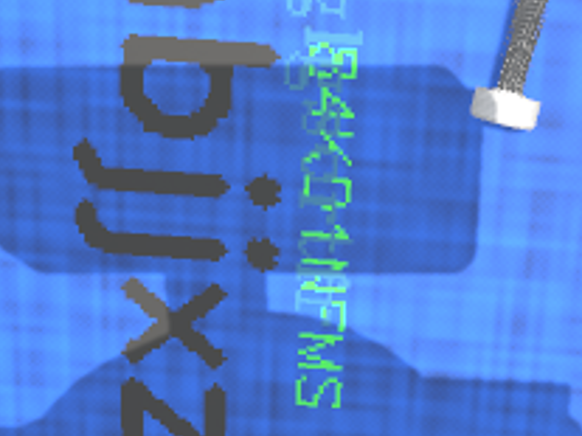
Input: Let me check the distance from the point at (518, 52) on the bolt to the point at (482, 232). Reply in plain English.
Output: That's roughly 28 mm.
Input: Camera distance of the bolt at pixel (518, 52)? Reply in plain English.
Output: The bolt at pixel (518, 52) sits about 144 mm away.
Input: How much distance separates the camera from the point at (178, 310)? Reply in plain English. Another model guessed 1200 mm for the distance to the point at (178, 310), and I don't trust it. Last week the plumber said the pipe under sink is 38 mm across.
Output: 164 mm from the camera.
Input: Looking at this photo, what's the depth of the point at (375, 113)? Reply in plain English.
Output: 155 mm.
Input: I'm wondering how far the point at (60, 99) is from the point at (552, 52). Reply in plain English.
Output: Just about 73 mm.
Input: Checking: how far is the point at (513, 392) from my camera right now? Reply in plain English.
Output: I'd estimate 158 mm.
